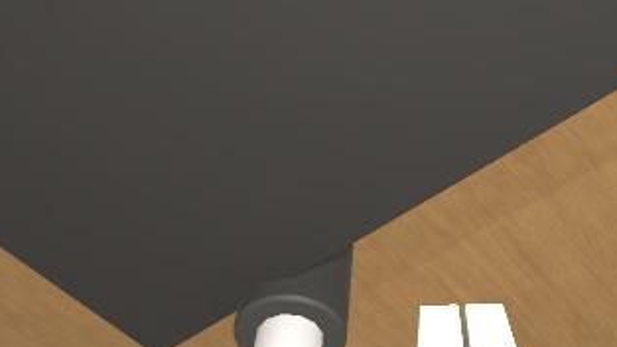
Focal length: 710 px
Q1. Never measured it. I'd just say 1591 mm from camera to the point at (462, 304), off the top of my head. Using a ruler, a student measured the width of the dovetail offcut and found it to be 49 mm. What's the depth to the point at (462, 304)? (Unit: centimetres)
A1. 186.4

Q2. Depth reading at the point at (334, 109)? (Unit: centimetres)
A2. 46.8

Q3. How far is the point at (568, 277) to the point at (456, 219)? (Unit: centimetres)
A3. 35.2

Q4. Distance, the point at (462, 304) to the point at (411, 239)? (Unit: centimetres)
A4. 26.7

